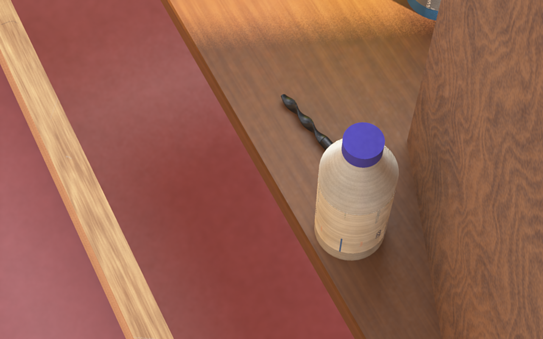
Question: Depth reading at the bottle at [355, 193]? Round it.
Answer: 70 cm

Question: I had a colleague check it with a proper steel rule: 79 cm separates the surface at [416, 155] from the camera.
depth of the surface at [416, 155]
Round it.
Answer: 79 cm

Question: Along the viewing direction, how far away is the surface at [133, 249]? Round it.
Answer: 174 cm

